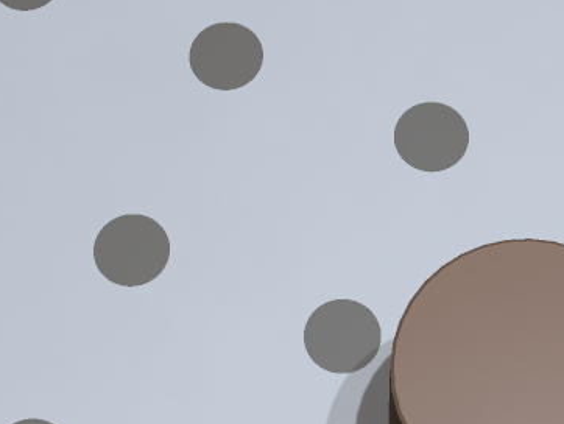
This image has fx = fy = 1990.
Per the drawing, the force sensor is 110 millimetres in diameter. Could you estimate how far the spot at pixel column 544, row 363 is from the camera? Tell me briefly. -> 340 millimetres.
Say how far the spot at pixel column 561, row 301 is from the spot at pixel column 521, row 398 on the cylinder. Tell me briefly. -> Straight line: 19 millimetres.
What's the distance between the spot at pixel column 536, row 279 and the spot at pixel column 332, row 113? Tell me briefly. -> 88 millimetres or so.
